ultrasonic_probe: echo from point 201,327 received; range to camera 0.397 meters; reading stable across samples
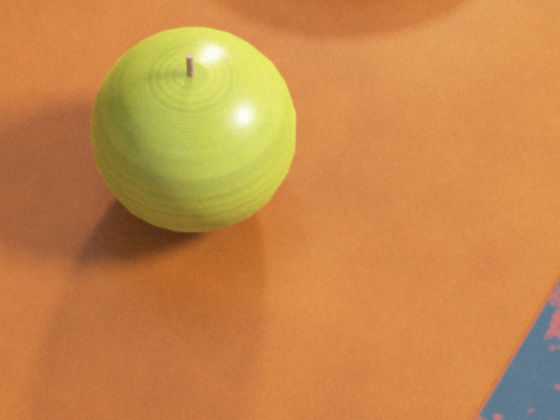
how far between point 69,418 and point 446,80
0.169 meters
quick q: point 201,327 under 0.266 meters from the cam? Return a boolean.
false
